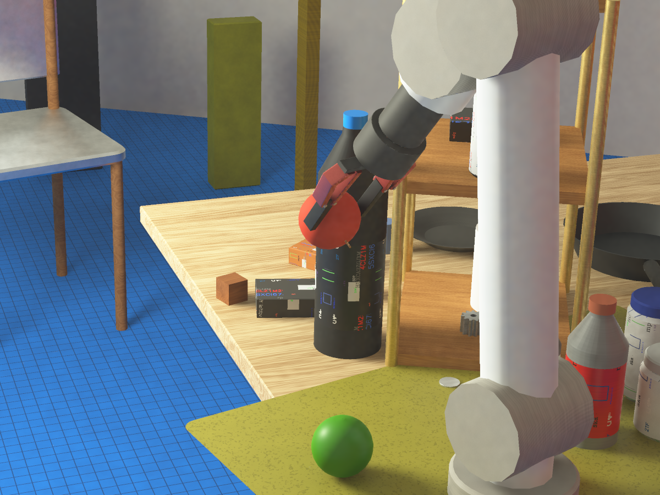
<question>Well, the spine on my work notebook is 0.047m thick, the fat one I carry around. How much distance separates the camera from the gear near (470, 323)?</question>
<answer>It's 1.76m away.</answer>
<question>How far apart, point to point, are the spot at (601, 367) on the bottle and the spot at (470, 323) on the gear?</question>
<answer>Estimated: 0.29m.</answer>
